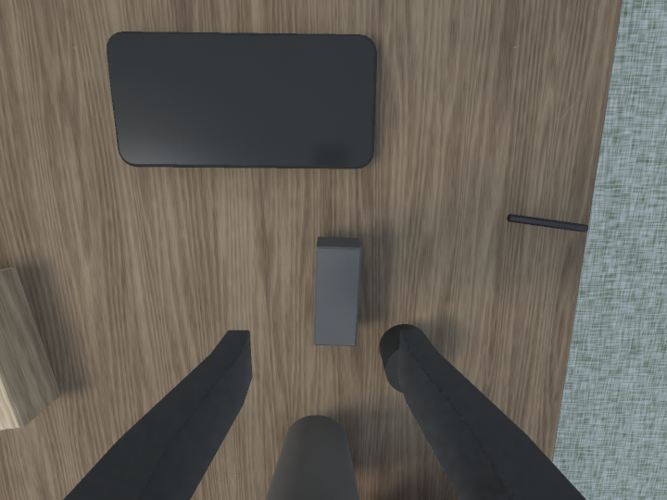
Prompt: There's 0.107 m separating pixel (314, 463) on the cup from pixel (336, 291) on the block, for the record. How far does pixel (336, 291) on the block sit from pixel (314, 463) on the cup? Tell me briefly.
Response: Straight line: 0.107 m.

